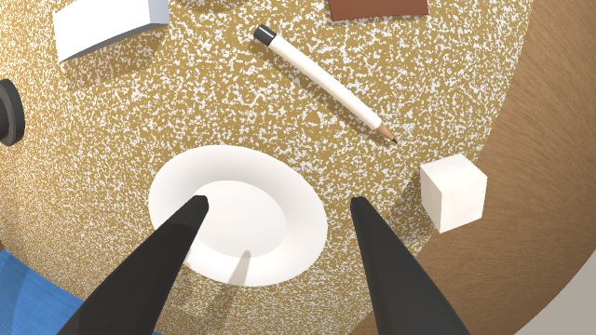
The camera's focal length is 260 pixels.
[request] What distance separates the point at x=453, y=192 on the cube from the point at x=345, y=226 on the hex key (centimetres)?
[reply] ~10.9cm
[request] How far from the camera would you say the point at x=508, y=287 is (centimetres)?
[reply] ~165.5cm
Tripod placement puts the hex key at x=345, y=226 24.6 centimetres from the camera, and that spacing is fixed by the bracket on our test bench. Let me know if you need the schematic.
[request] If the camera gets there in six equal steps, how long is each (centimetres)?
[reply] 4.1cm
